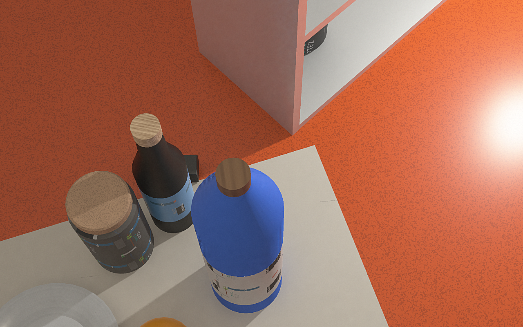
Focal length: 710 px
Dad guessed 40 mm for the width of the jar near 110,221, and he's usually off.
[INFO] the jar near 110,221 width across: 72 mm
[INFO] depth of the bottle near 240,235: 642 mm
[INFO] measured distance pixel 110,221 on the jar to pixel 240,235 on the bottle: 181 mm
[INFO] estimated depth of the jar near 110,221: 755 mm
